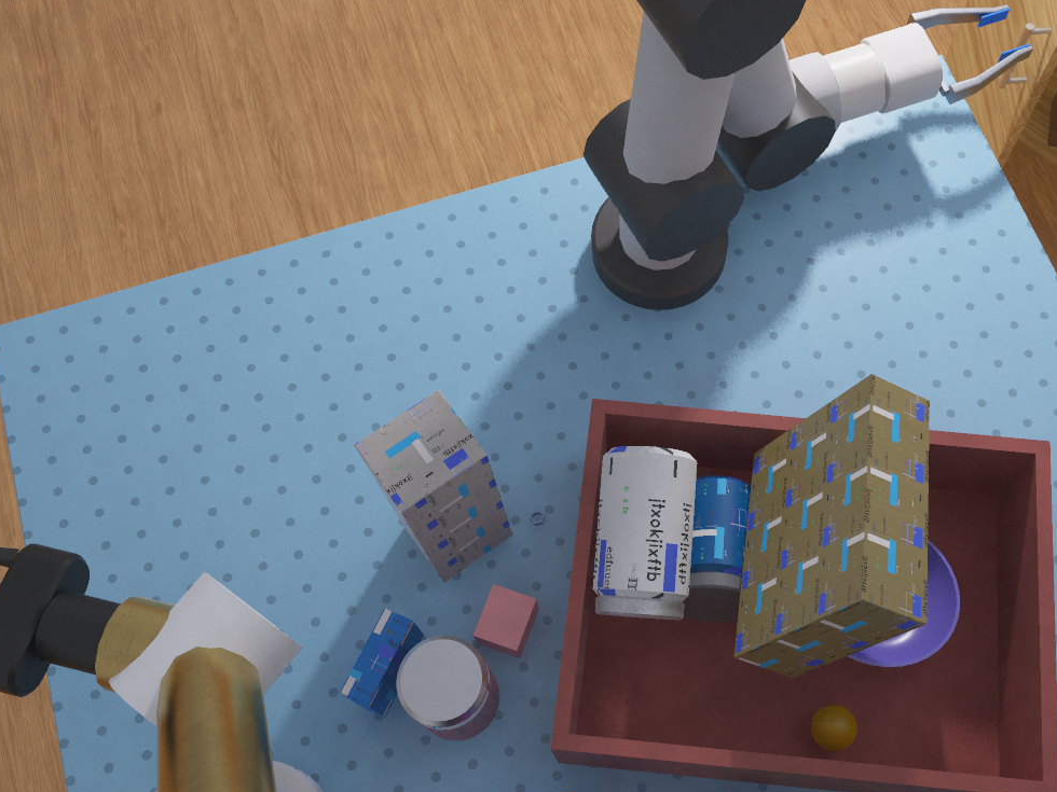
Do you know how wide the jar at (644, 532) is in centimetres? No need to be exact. 8
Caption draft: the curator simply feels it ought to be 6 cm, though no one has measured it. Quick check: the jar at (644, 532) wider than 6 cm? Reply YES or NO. YES
